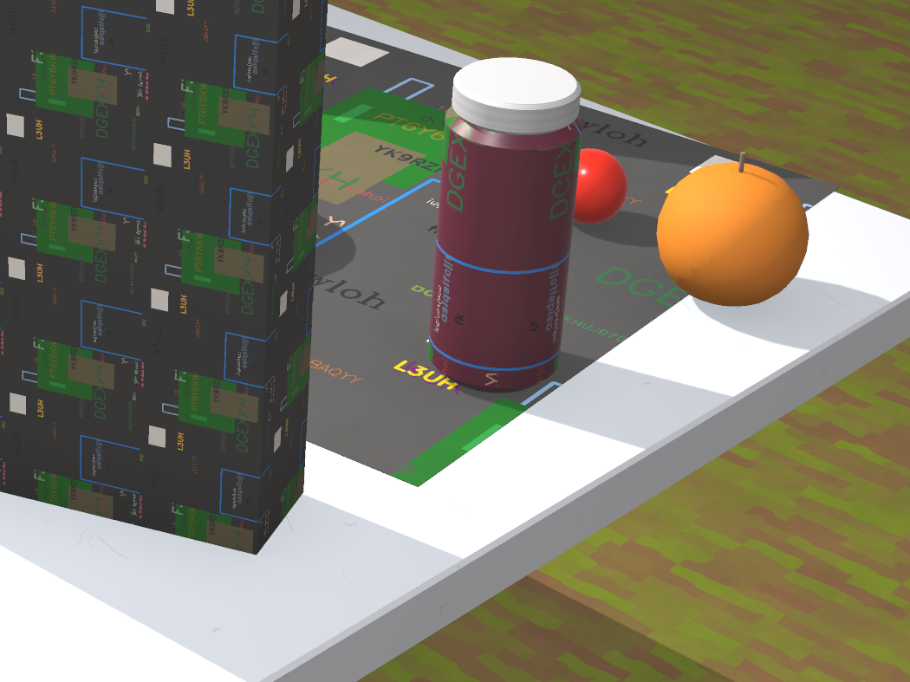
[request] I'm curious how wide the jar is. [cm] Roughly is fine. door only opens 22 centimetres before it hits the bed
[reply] about 6 centimetres
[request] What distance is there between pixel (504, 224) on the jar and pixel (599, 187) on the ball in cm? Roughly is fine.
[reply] about 20 centimetres
